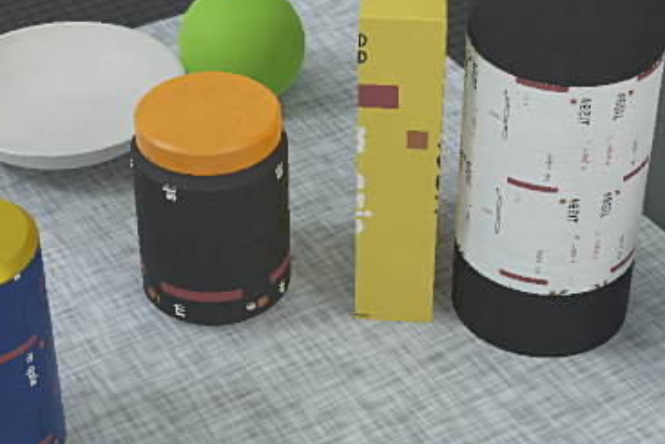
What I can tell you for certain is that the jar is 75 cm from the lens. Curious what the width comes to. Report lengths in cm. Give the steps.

Depth = 75.0 cm (given)
Opposite edges: (136, 202), (288, 196)
Span in pixels = sqrt((288 - 136)^2 + (202 - 196)^2) = 152 px
Focal length ≈ 1590 px
Actual span = depth * span in pixels / focal length = 75.0 * 152 / 1590 = 7.2 cm
